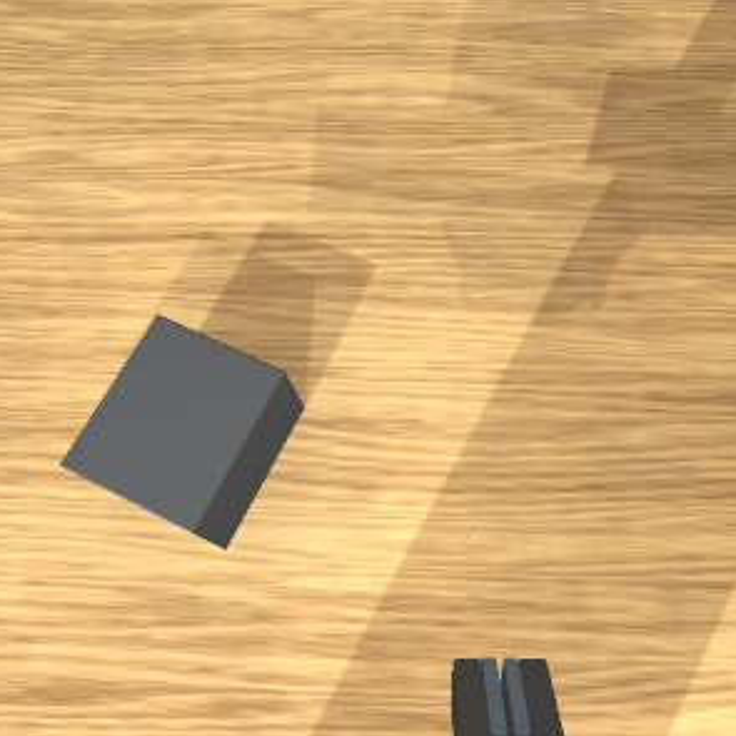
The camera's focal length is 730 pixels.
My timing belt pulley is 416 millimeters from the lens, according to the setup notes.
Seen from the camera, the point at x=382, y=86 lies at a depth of 276 millimeters.
